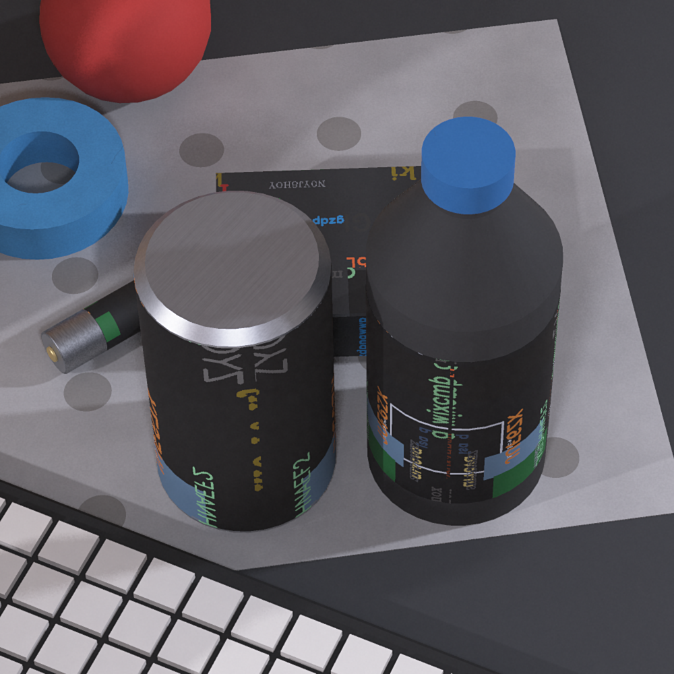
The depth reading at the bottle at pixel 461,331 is 86.1 cm.
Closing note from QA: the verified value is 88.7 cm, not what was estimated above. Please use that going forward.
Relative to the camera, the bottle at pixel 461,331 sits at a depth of 88.7 cm.
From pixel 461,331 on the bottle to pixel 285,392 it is 6.9 cm.
